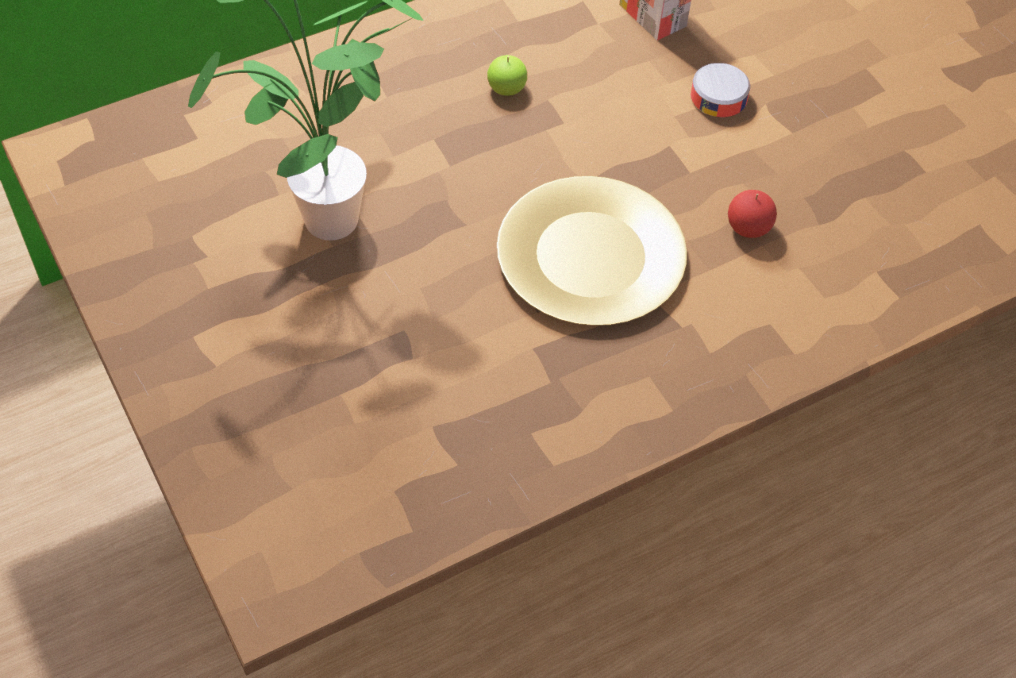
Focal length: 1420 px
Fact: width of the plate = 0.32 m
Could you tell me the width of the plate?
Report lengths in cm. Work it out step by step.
Physical size = 32.0 cm (from the question)
So the width is 32.0 cm.
